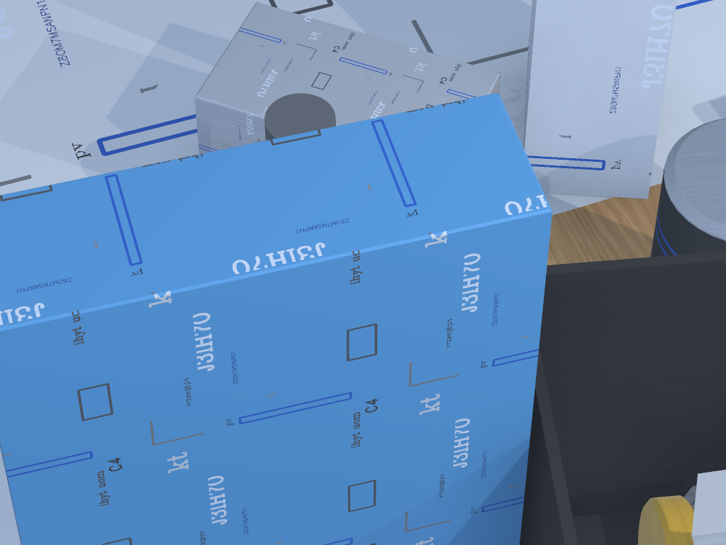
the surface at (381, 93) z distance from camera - 40.8in.
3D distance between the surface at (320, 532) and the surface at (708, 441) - 8.3in.
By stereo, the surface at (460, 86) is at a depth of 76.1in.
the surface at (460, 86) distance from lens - 76.1in.
